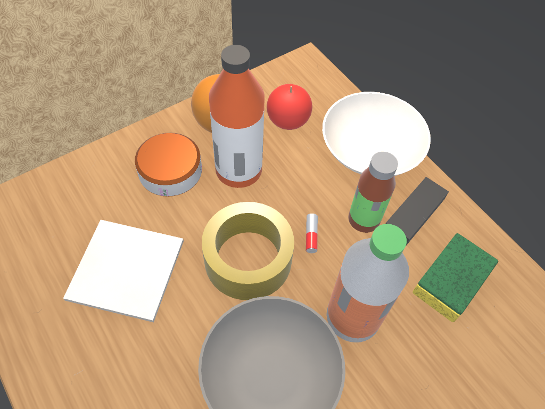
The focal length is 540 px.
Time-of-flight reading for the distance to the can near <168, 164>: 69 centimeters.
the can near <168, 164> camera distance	69 centimeters
